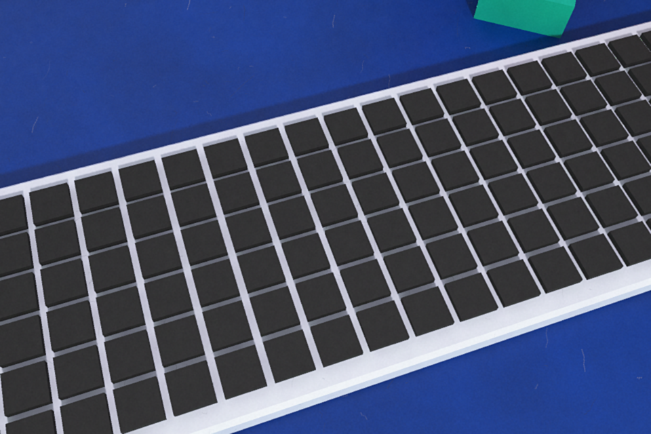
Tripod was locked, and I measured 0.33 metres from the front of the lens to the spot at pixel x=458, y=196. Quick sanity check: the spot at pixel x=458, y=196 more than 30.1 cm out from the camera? Yes
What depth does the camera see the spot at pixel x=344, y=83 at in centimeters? 39
